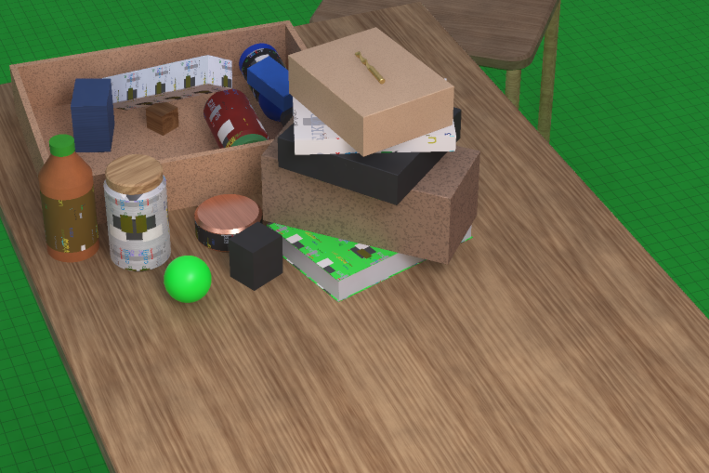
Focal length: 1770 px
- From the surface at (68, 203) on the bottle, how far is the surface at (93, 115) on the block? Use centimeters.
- My estimate is 24 centimetres.
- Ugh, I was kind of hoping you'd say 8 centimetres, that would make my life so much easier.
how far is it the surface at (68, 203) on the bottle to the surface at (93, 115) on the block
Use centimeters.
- Around 24 centimetres.
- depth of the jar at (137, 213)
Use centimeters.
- Depth: 212 centimetres.
